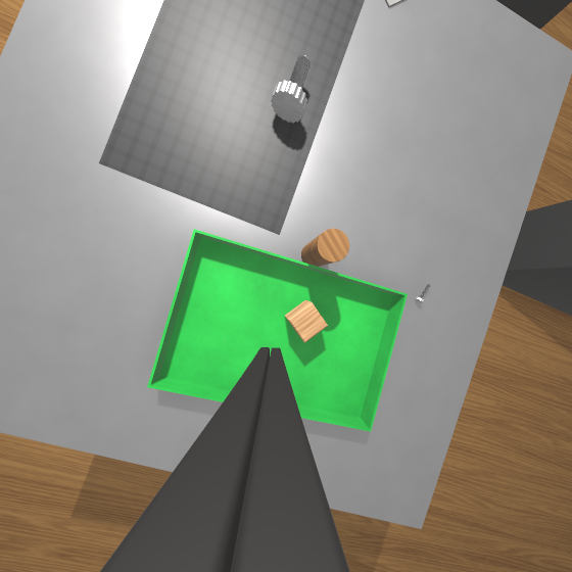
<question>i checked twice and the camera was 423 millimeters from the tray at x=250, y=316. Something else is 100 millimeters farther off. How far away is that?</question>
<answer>523 millimeters.</answer>
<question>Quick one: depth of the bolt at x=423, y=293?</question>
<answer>469 millimeters.</answer>
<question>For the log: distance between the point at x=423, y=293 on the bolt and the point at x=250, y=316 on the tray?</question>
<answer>369 millimeters.</answer>
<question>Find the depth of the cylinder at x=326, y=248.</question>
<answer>327 millimeters.</answer>
